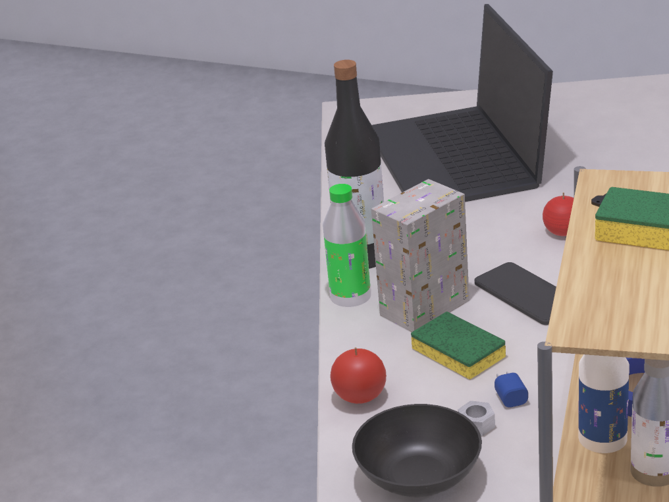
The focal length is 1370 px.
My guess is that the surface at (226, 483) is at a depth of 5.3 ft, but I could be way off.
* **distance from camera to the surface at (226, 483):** 10 ft
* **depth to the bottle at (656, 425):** 4.8 ft
